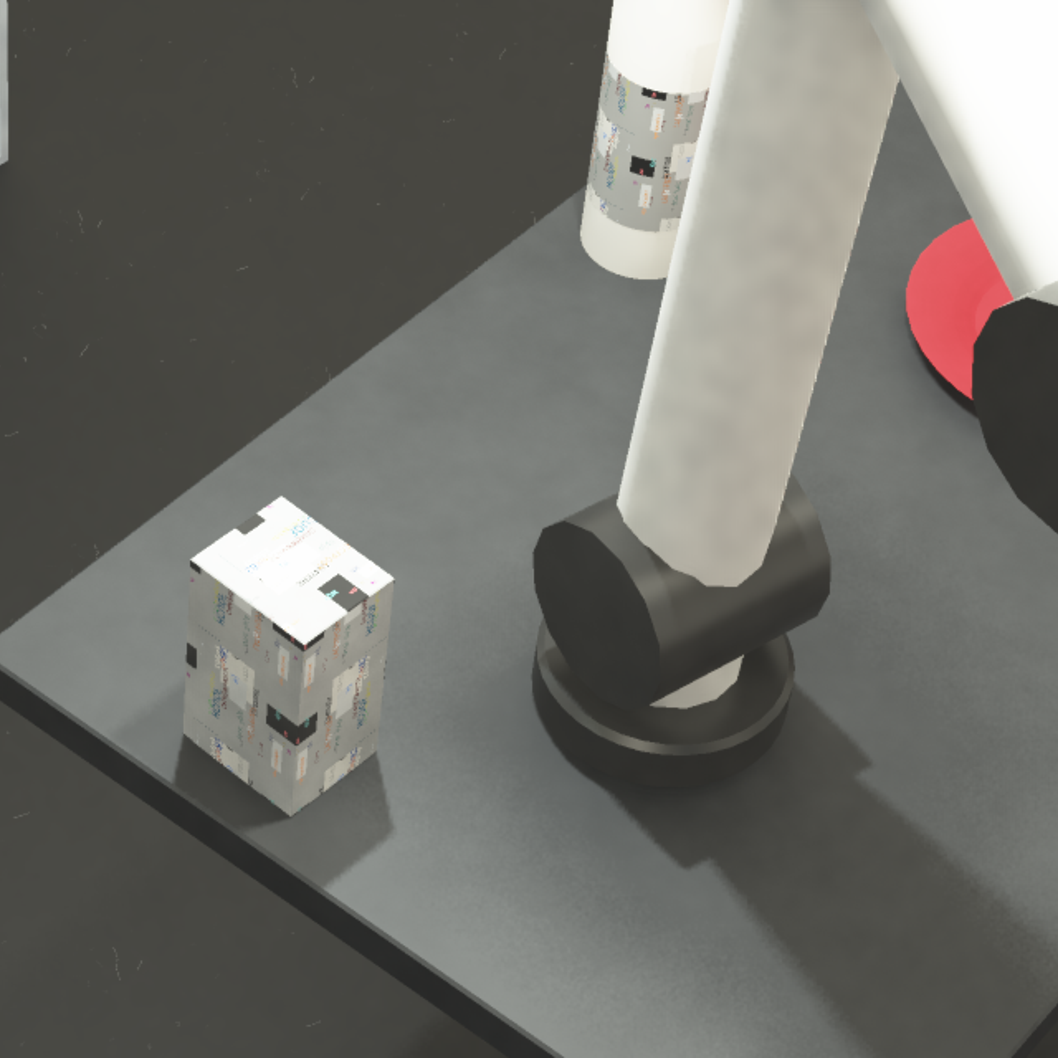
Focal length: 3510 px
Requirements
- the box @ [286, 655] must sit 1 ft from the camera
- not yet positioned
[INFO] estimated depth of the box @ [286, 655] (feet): 6
